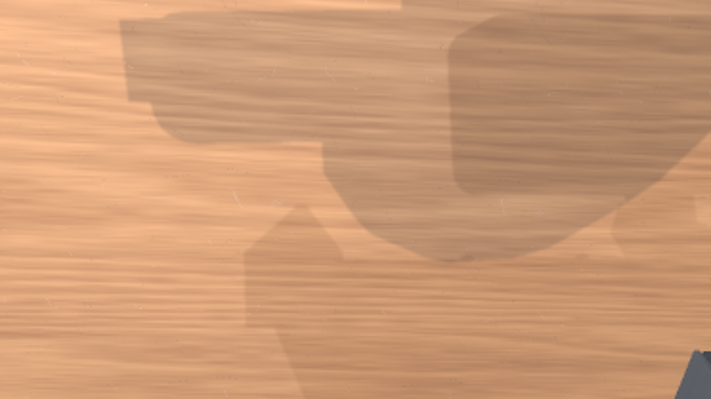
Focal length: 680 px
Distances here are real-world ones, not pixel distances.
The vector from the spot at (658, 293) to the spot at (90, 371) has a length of 39cm.
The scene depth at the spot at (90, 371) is 45cm.
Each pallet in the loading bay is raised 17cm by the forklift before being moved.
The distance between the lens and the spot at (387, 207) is 42cm.
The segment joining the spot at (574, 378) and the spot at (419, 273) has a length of 16cm.
